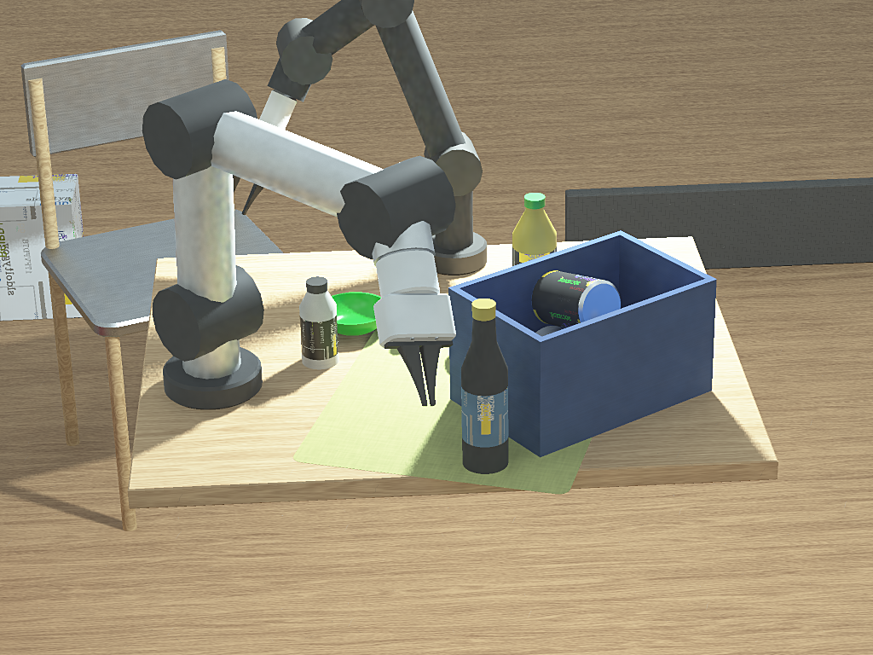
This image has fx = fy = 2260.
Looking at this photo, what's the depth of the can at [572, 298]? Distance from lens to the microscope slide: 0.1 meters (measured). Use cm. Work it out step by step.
Physical size ≈ 6.9 cm
Endpoints: (571, 326), (581, 276)
Apparent size = √((581 − 571)² + (326 − 276)²) = 51 px
Distance from the camera = focal length × physical size / apparent size = 2260 × 6.9 / 51 = 305.8 cm
